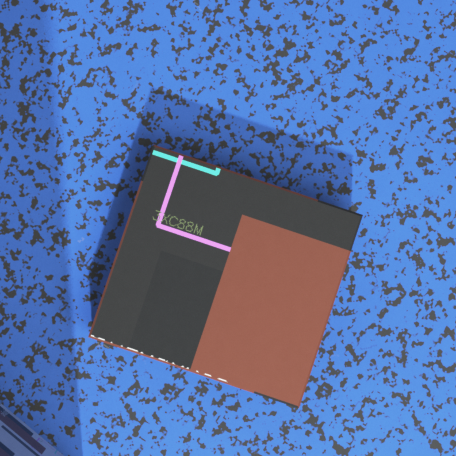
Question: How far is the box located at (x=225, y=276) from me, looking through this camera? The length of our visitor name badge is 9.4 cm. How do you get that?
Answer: Real size ~ 8.0 cm
Endpoints: (120, 241), (330, 311)
Apparent size = sqrt((330 - 120)**2 + (311 - 241)**2) = 221 px
Focal length ~ 1160 px
Distance = focal length * real size / apparent size = 1160 * 8.0 / 221 = 42.0 cm
